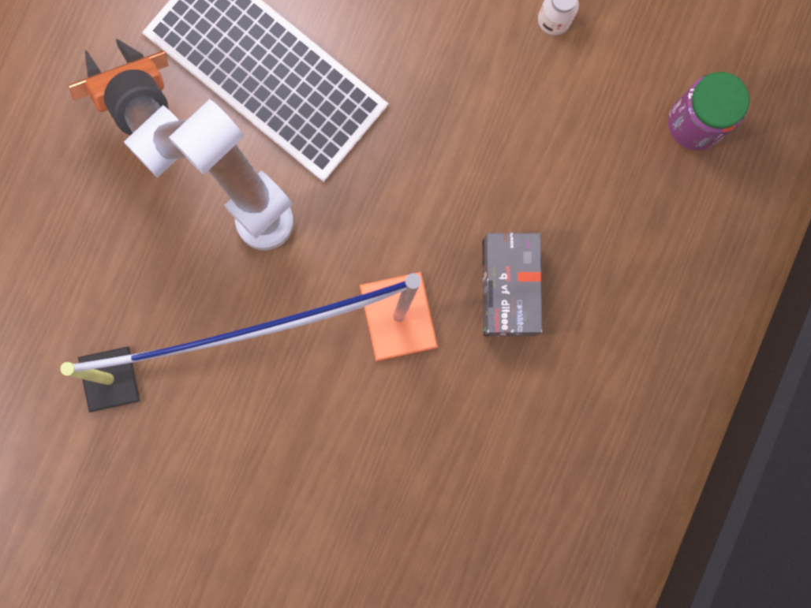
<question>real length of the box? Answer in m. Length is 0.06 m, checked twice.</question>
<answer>Using the given value, 0.06 m.</answer>
